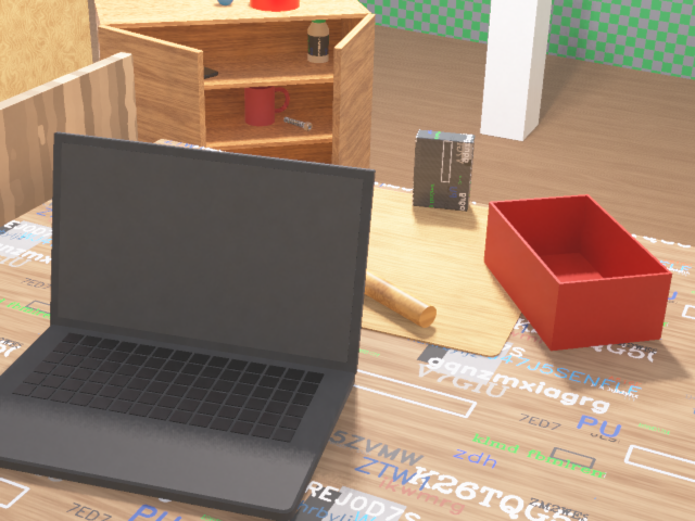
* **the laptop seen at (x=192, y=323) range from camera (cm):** 106.2
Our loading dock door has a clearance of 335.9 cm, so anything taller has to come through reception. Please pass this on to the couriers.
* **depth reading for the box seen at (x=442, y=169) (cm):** 137.7
